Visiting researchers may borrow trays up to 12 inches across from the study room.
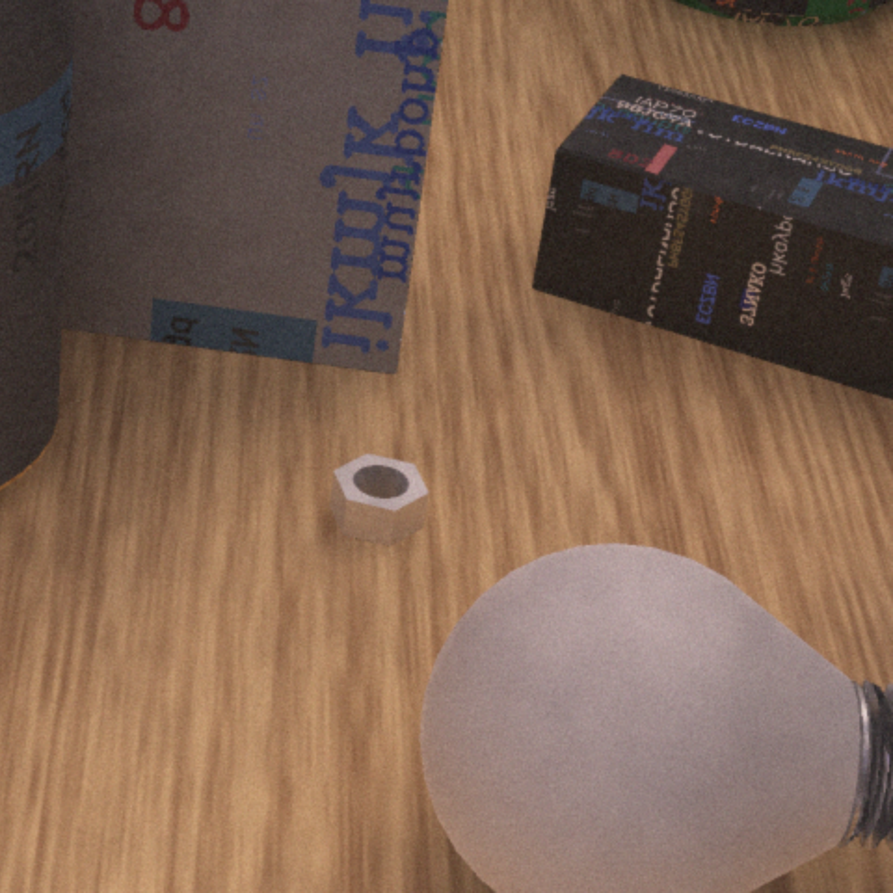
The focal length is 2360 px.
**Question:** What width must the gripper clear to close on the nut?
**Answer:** roughly 0.7 inches

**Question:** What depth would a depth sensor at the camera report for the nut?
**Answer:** Estimated at 17.3 inches.

